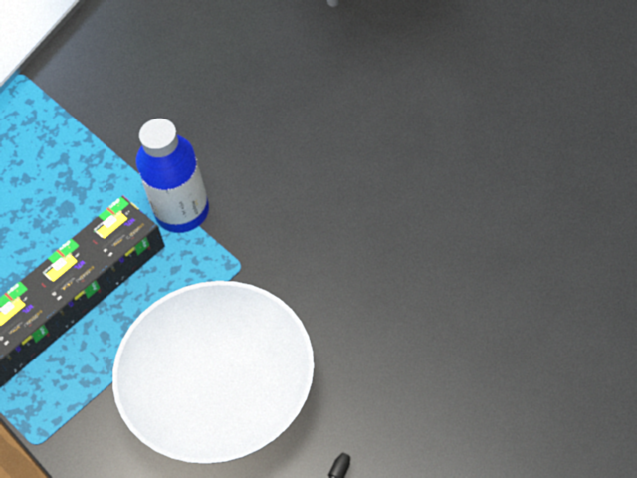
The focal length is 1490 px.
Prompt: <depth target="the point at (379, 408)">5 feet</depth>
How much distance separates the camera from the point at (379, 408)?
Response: 5 feet

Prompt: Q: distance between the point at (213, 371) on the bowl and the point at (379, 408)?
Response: 0.6 feet

